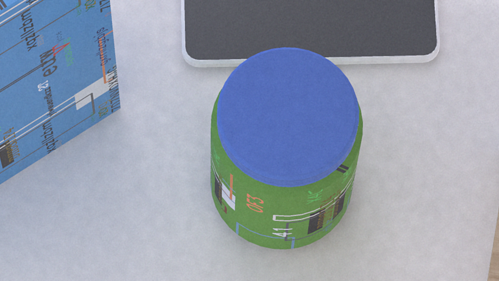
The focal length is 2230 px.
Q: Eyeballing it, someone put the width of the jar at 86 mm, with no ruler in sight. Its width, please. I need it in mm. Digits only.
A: 79
